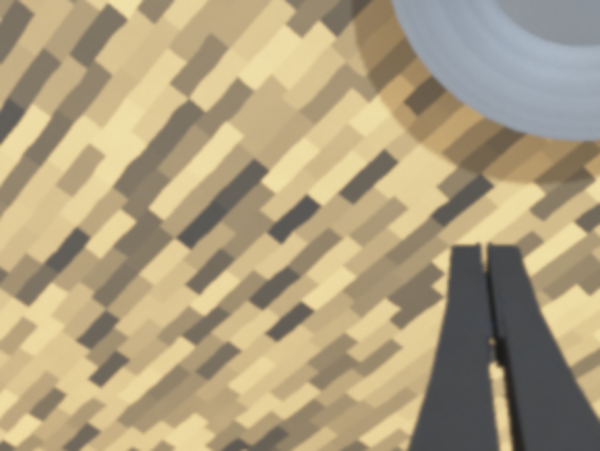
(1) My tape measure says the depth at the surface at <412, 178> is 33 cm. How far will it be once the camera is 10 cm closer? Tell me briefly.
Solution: That comes to 23 cm.
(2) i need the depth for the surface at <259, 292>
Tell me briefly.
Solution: That's 38.5 cm.
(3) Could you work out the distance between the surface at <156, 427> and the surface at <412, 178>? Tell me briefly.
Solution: 23.6 cm
